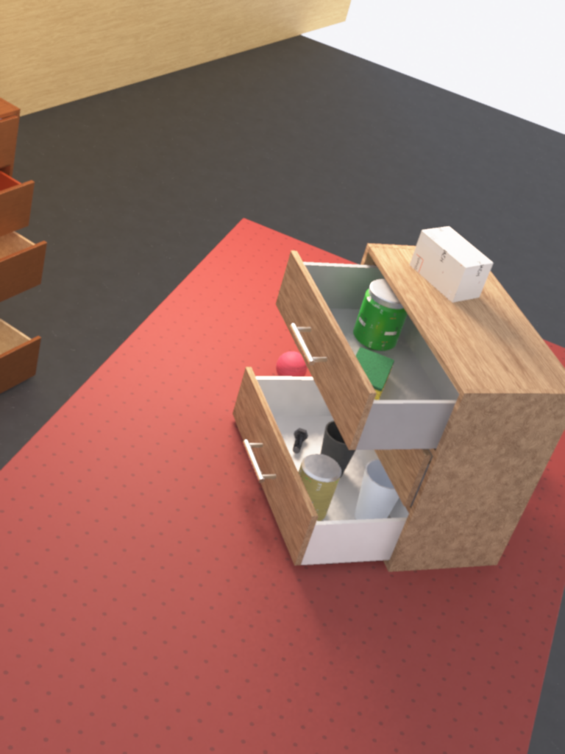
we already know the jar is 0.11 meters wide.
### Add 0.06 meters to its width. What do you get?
0.17 meters

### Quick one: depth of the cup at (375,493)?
approx. 2.81 meters

